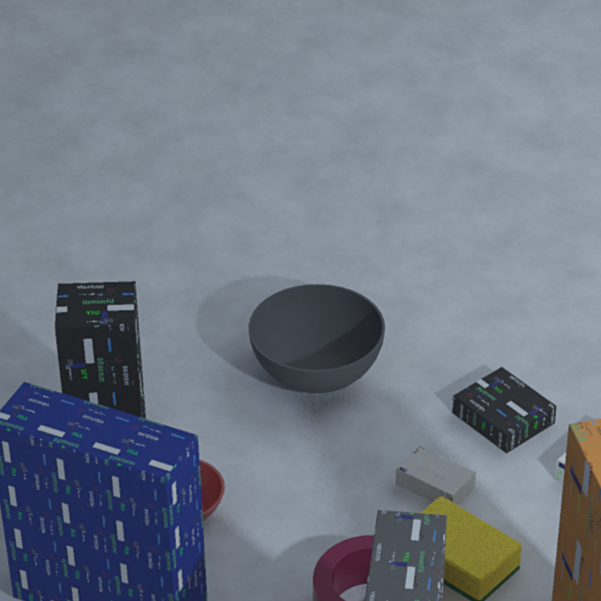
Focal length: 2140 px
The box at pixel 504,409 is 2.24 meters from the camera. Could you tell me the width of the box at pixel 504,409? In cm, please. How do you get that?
Distance from the camera ≈ 224.0 cm, as given
Opposite edges: (471, 385), (537, 433)
Span in pixels = √((537 - 471)² + (433 - 385)²) = 82 px
Real span = distance from the camera × span in pixels / focal length = 224.0 × 82 / 2140 = 8.6 cm
